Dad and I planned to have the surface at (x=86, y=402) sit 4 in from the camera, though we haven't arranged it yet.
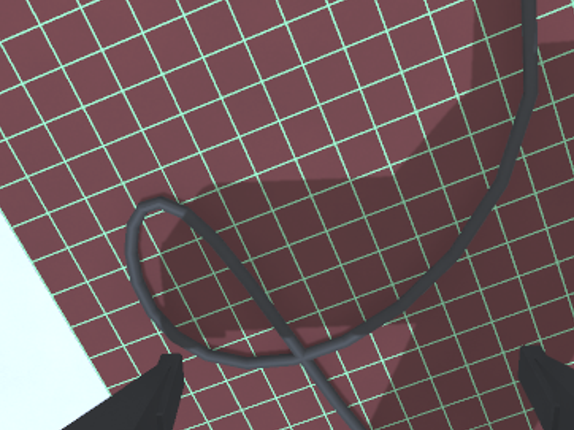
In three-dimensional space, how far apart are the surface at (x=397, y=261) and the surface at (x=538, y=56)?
3 in
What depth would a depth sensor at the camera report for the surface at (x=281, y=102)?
7 in
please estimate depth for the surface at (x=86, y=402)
8 in
